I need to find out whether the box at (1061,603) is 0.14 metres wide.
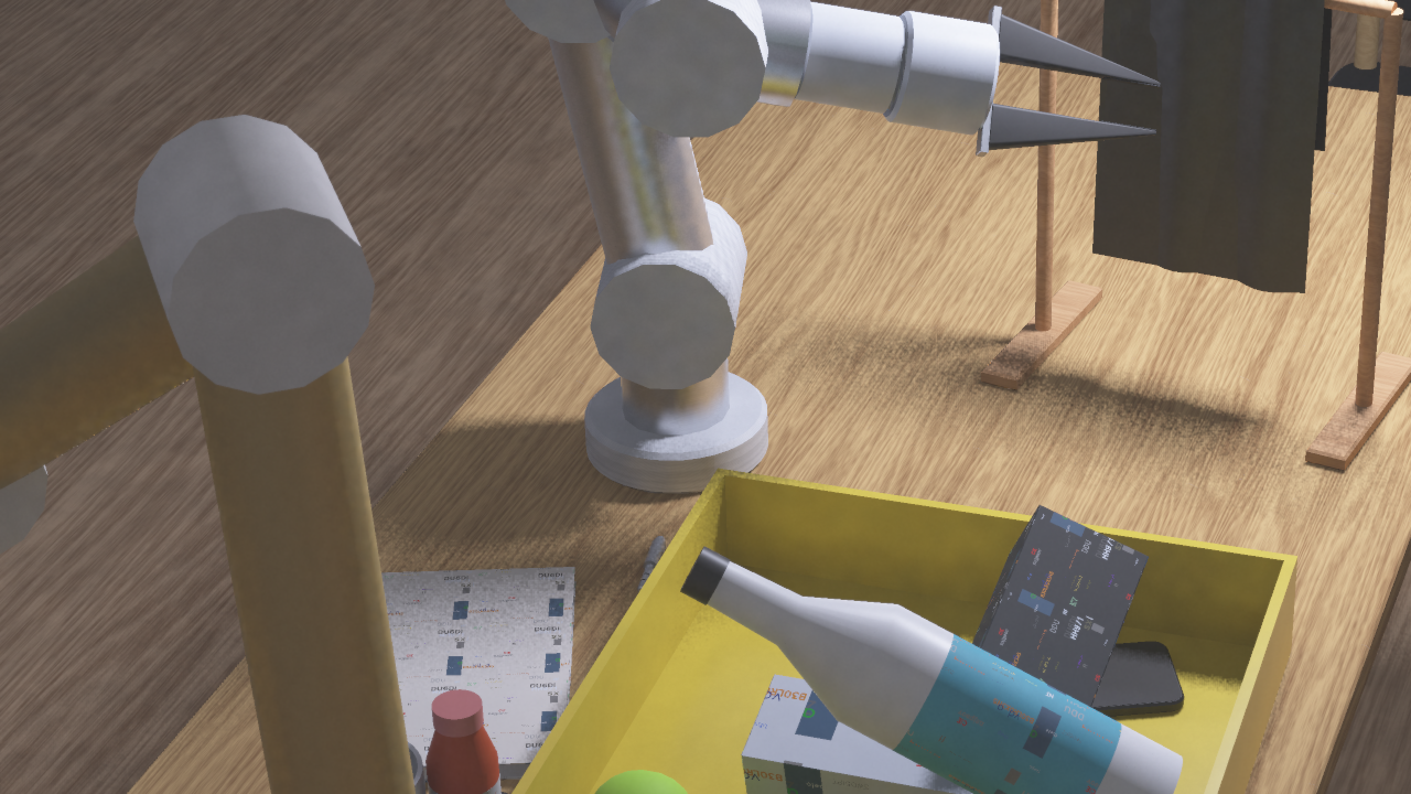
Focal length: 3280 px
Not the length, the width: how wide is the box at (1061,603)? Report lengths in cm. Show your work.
Depth ≈ 199.3 cm
Edges: (1000, 578), (1120, 629)
Size in the image = √((1120 - 1000)² + (629 - 578)²) = 130 px
Real size = depth × size in the image / focal length = 199.3 × 130 / 3280 = 7.9 cm
